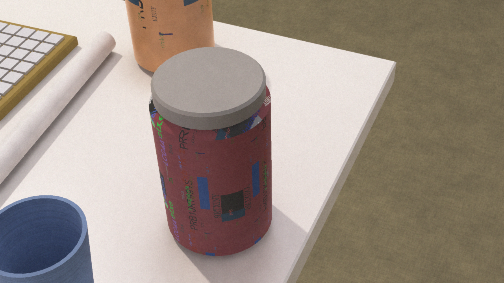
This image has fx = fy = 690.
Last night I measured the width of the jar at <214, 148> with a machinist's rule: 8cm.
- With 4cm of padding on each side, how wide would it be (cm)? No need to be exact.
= 16
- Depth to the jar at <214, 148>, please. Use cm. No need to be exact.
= 44
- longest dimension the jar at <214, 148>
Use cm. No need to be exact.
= 16
